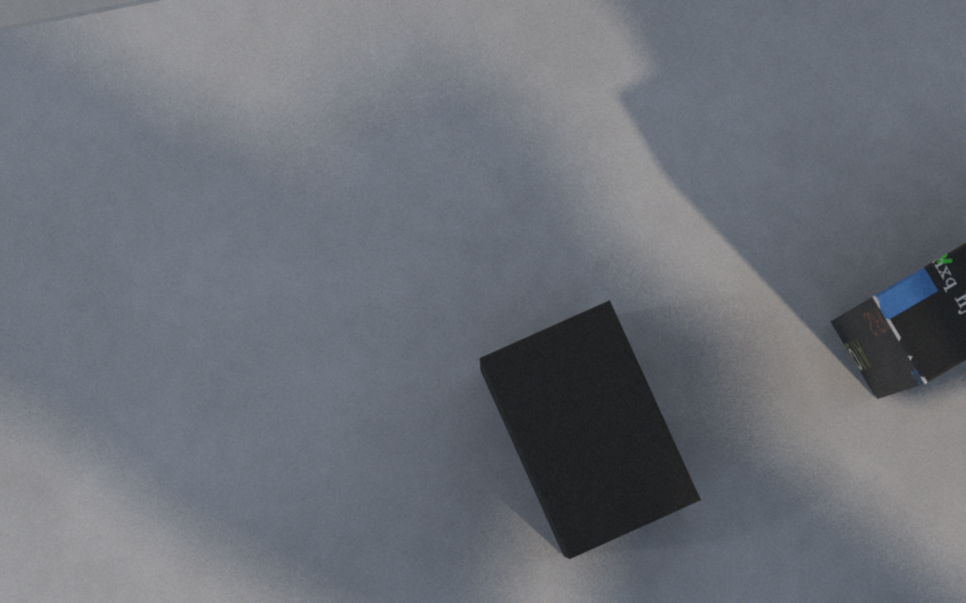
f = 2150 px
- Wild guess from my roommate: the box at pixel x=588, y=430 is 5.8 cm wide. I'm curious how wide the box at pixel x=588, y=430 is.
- 4.2 cm
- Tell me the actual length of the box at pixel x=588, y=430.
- 6.2 cm
